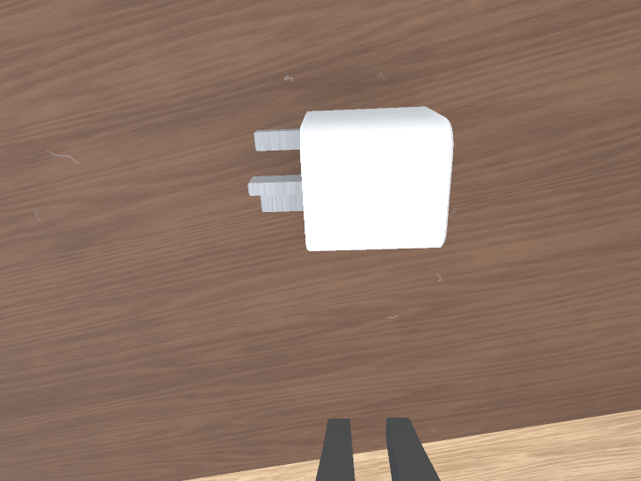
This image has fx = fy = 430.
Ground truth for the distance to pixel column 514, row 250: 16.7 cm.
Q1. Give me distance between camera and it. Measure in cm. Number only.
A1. 16.7

